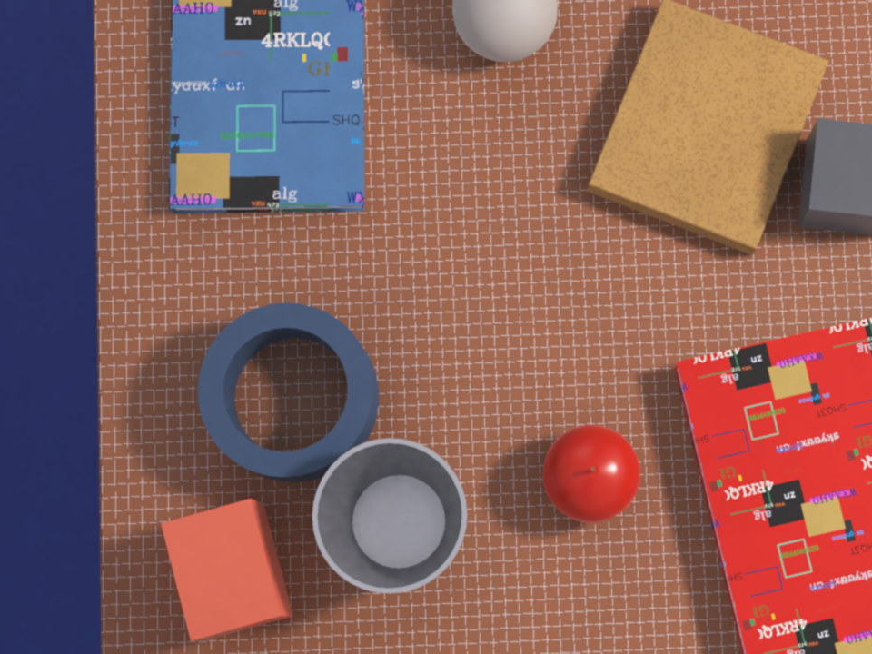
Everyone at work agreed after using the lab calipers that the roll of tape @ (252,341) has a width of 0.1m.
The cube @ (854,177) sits 1.2m from the camera.
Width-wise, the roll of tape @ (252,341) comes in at 0.1m.
